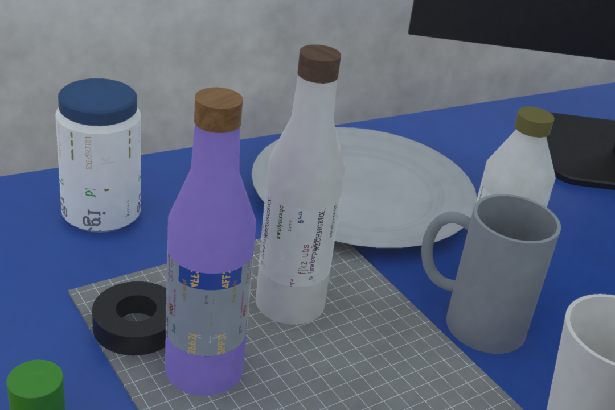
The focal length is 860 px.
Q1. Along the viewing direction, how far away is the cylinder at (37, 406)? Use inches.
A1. ~21.7 inches

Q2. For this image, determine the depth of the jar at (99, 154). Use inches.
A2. ~29.5 inches

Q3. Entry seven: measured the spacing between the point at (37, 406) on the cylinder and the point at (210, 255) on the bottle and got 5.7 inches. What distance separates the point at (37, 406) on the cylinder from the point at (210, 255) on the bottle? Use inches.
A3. 5.7 inches

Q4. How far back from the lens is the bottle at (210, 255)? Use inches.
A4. ~22.3 inches

